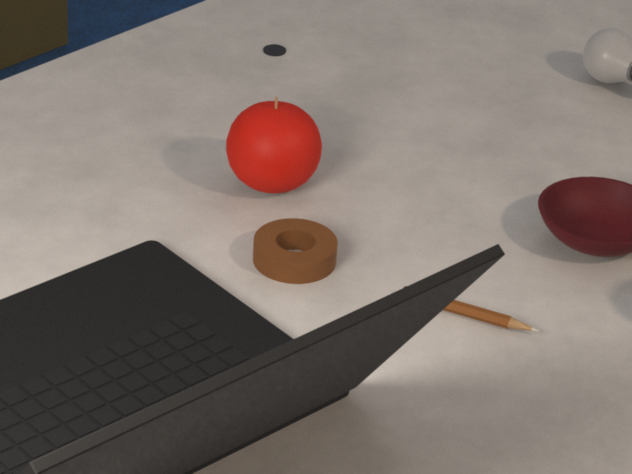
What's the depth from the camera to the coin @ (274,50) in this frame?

approximately 70.2 inches

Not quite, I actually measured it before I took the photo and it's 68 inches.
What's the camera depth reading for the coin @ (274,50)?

68 inches

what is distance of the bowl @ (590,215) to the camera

approximately 59.2 inches

